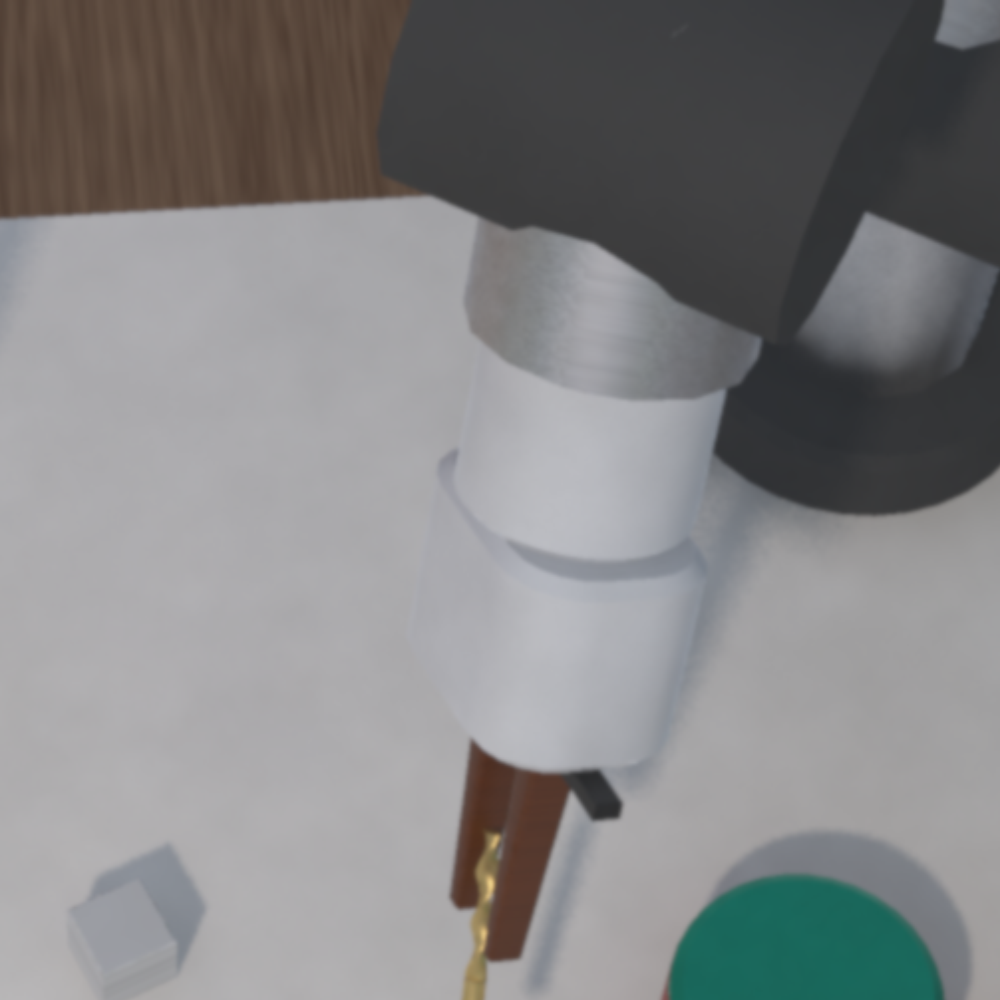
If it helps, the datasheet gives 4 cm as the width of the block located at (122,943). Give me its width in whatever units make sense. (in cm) 4
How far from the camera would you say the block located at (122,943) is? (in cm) 152.9
